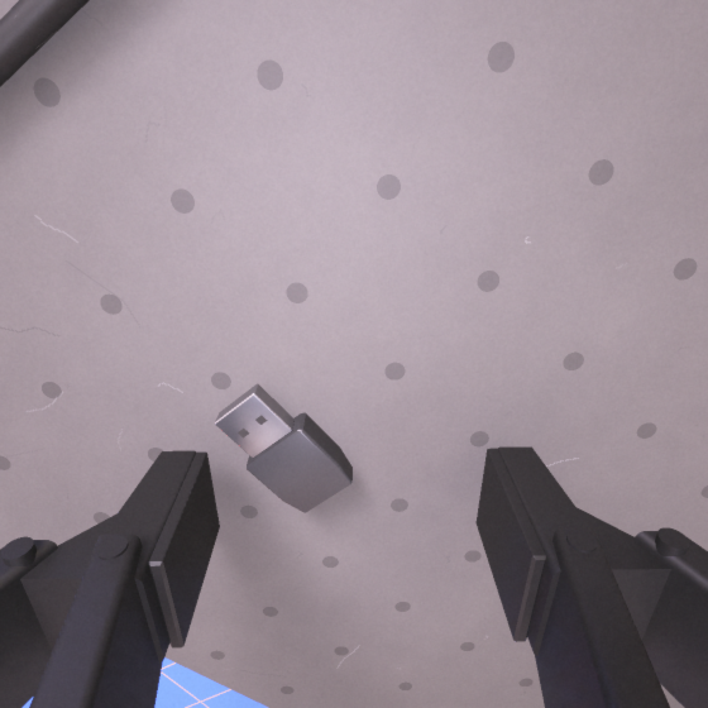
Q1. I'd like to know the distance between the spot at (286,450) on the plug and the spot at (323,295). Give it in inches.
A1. Somewhere around 1.4 inches.

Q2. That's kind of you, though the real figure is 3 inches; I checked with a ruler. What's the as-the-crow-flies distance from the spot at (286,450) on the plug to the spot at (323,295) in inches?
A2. You said it's 3 inches.

